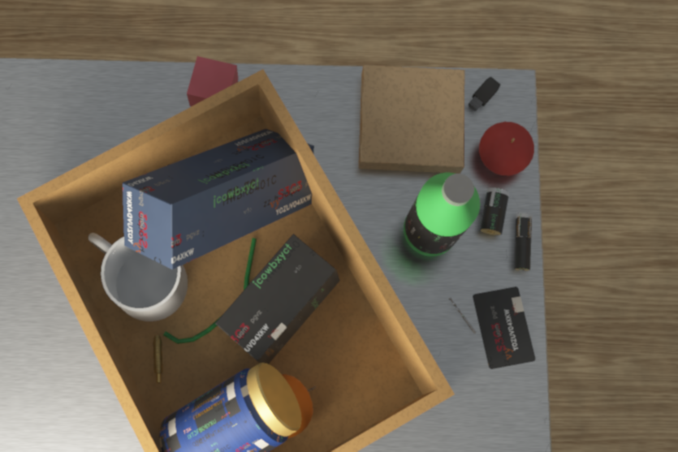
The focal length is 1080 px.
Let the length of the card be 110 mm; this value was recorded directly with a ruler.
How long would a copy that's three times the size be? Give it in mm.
330
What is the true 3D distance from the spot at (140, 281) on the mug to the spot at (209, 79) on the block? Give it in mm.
325
